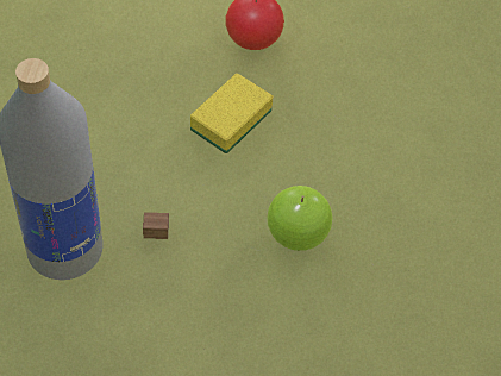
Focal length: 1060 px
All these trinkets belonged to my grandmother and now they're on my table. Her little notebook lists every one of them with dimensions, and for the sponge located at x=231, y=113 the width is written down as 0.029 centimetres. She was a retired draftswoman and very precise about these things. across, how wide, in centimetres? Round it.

About 7 centimetres, going by the photo. Is 0.029 centimetres a typo?

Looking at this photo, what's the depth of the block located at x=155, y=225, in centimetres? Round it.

Around 122 centimetres.

